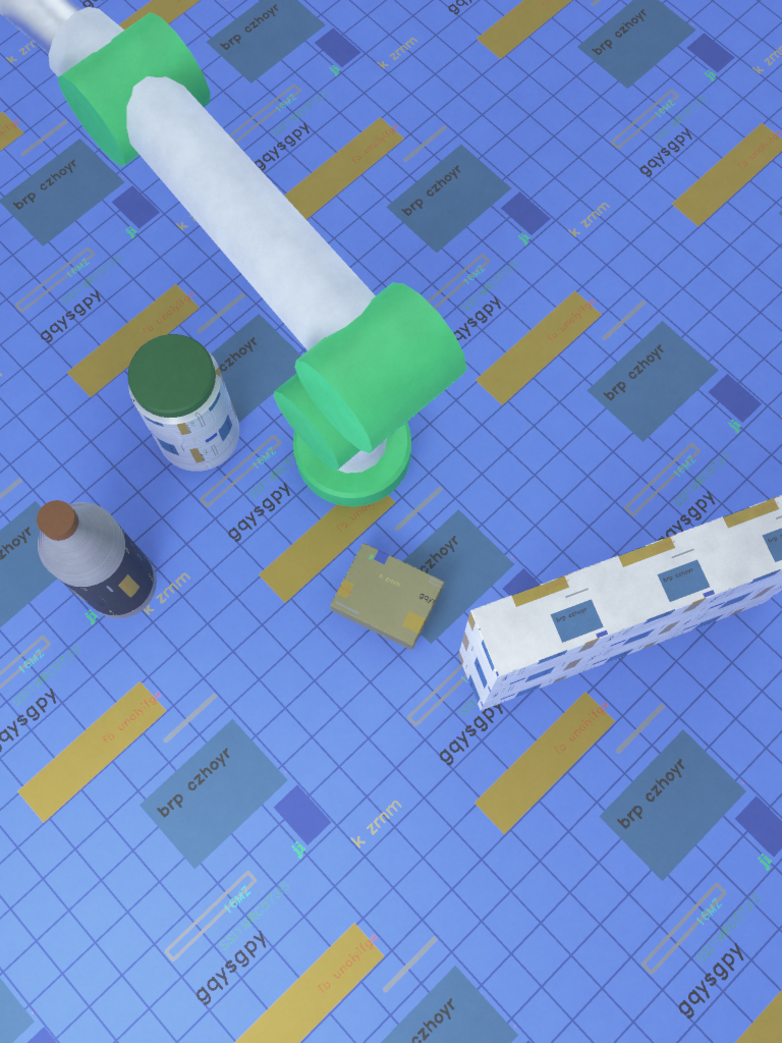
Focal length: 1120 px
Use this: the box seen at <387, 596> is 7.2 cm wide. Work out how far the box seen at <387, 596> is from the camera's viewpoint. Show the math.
Physical size = 7.2 cm (from the question)
Endpoints: (347, 575), (429, 616)
Apparent size = sqrt((429 - 347)**2 + (616 - 575)**2) = 92 px
Distance from the camera = focal length * physical size / apparent size = 1120 * 7.2 / 92 = 87.7 cm
